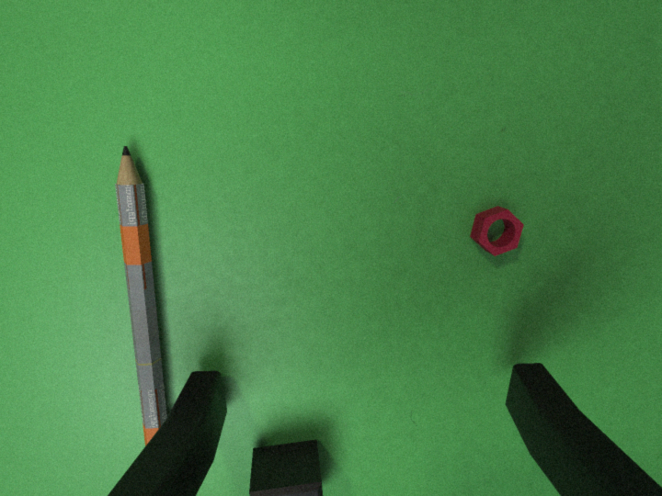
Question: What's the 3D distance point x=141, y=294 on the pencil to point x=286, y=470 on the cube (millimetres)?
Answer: 71 mm

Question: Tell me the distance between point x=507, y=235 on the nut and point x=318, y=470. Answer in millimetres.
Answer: 95 mm

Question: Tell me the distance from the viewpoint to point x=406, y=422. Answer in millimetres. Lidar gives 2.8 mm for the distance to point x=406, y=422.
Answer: That 2.8 mm doesn't fit this picture. I'd estimate 153 mm.

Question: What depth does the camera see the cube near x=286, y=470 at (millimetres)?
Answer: 136 mm

